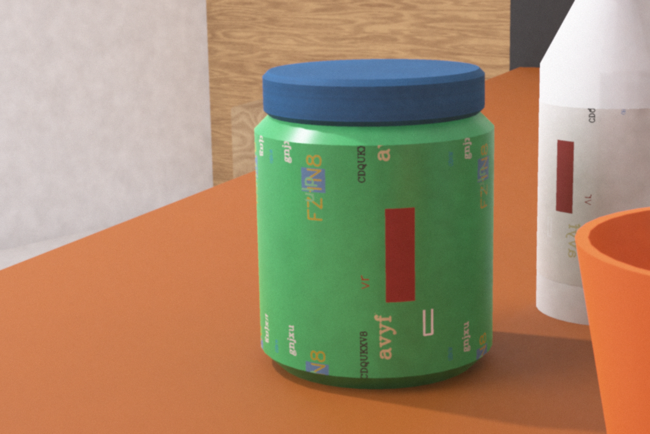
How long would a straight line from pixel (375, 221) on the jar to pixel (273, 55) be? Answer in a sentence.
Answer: The distance is about 4043 mm.
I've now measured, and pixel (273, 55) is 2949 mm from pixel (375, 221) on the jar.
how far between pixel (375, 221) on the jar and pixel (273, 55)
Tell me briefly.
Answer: 2949 mm
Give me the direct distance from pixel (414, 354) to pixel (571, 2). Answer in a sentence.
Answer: I get 798 mm.
